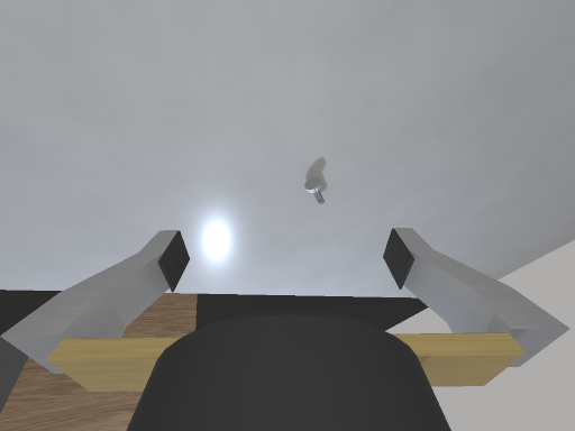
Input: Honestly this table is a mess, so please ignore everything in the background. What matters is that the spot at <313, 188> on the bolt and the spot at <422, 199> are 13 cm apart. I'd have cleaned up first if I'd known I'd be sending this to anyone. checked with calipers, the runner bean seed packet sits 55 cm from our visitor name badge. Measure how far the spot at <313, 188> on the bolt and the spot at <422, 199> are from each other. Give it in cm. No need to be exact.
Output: 13
